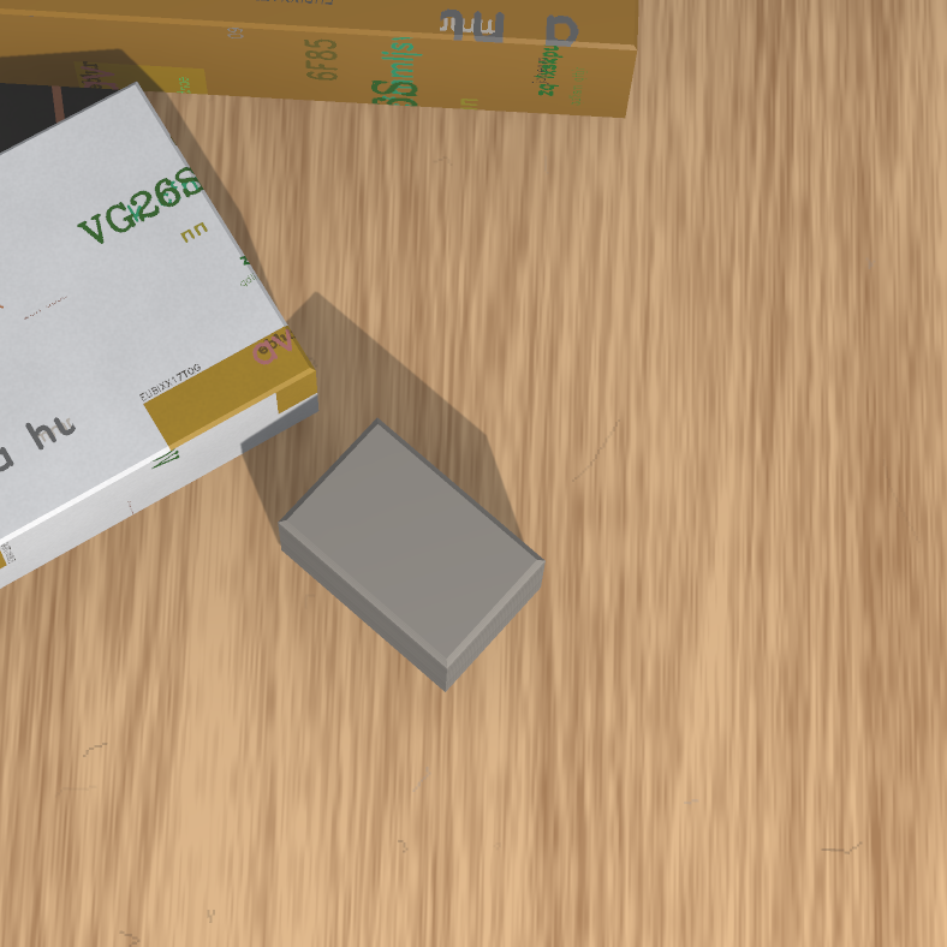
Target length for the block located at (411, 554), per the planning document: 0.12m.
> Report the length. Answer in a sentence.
The span of the block located at (411, 554) along its longest direction is 0.045m.
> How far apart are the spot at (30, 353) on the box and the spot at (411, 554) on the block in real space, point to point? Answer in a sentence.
The vector from the spot at (30, 353) on the box to the spot at (411, 554) on the block has a length of 0.082m.
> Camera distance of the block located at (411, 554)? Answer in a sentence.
Measured from the camera, the block located at (411, 554) is 0.59m away.
